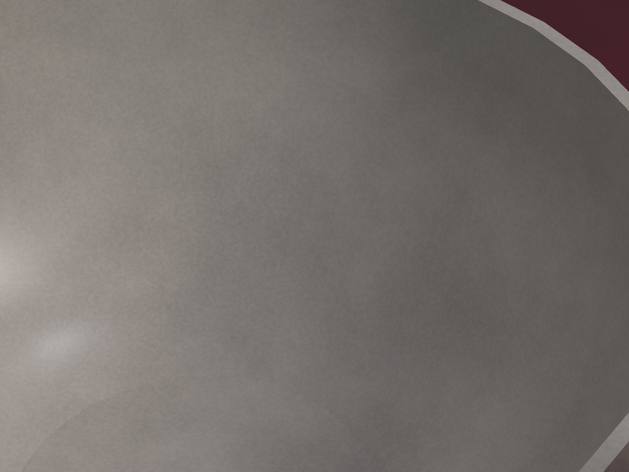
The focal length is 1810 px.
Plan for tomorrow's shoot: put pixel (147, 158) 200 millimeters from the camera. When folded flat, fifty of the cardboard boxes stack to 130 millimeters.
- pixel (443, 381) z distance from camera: 379 millimeters.
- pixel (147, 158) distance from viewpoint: 407 millimeters.
